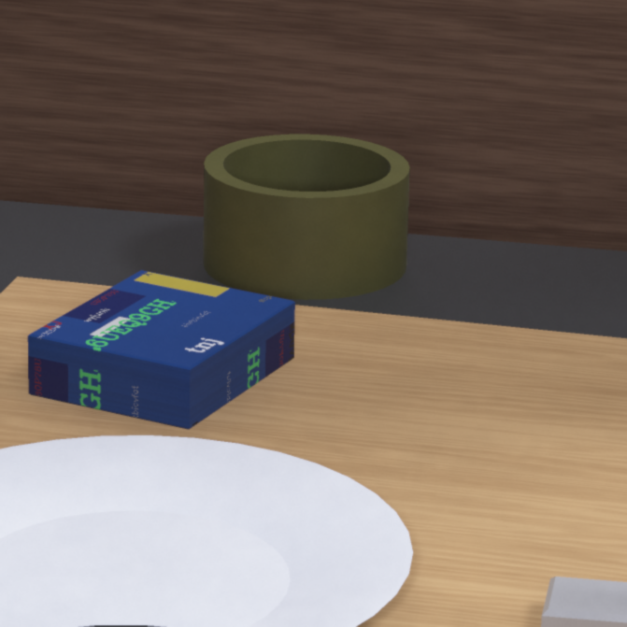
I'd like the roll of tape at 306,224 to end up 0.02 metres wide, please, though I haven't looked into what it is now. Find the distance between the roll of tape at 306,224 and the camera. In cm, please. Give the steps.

True span: about 9.1 cm
Endpoints: (204, 216), (408, 218)
Span in pixels = sqrt((408 - 204)^2 + (218 - 216)^2) = 204 px
Focal length: about 3060 px
Depth = focal length * true span / span in pixels = 3060 * 9.1 / 204 = 136.5 cm
